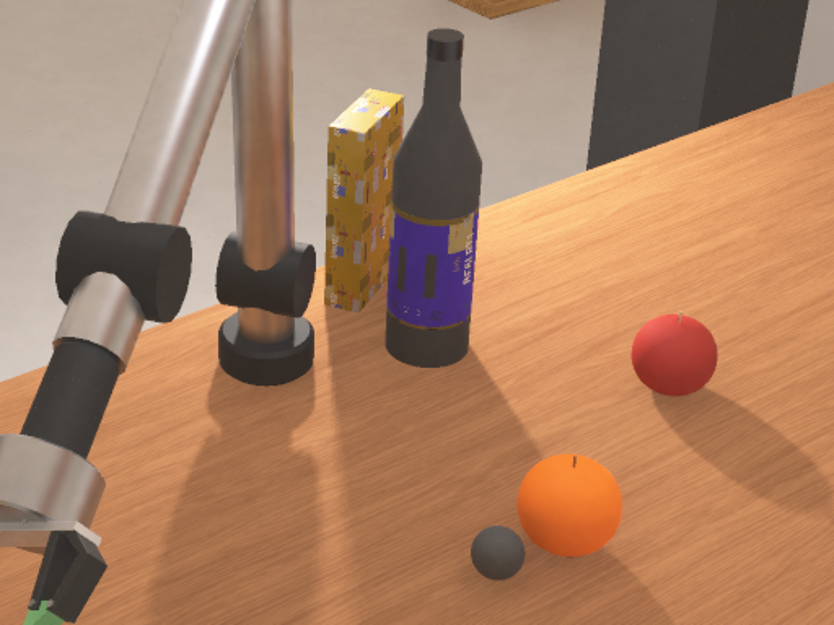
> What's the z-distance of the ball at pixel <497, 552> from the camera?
Roughly 45.6 inches from the viewpoint.
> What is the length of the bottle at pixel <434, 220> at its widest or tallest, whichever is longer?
That's around 12 inches.
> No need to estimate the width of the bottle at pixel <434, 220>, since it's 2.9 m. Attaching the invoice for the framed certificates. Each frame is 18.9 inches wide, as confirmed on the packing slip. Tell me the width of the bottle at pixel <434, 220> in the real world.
It looks closer to 2.9 inches, so I'd double-check that 2.9 m.
